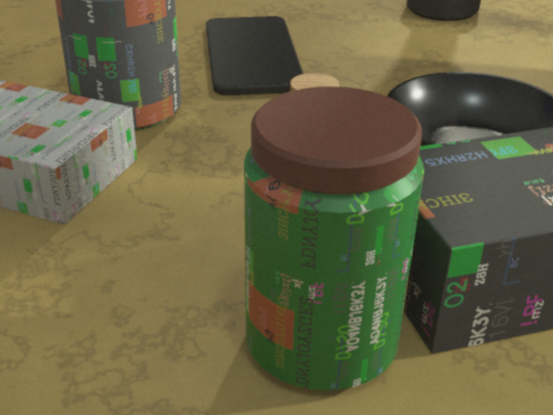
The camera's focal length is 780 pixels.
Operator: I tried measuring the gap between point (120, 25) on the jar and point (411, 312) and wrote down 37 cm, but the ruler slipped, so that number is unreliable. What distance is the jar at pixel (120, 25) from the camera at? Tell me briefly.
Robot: About 53.2 cm.
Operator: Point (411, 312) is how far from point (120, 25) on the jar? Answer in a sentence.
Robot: My estimate is 27.9 cm.
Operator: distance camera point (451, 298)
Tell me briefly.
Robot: Estimated at 37.2 cm.
